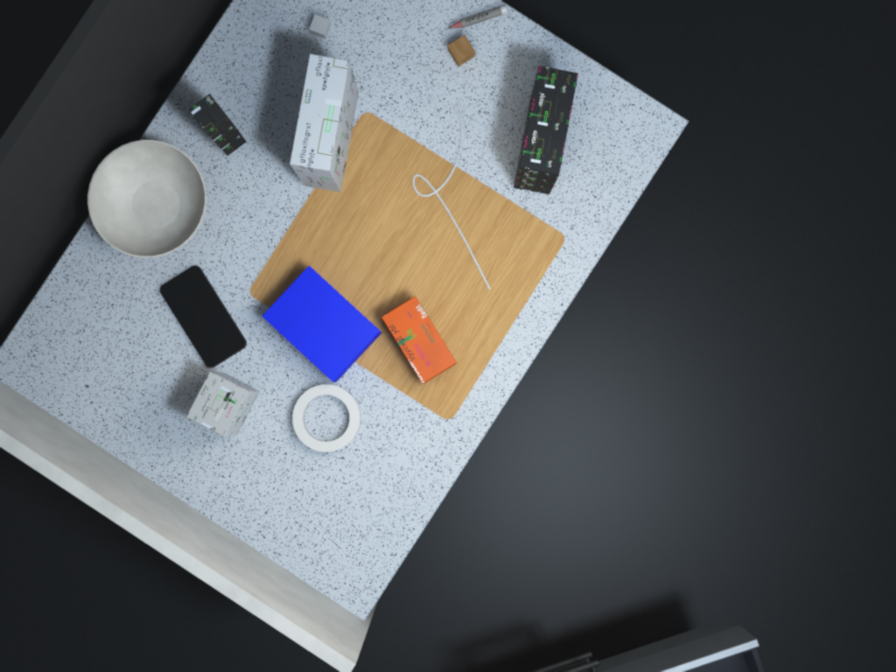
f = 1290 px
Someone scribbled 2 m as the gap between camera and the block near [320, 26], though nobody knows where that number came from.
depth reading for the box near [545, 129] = 1.94 m
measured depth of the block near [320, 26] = 2.11 m
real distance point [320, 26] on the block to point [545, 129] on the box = 0.44 m
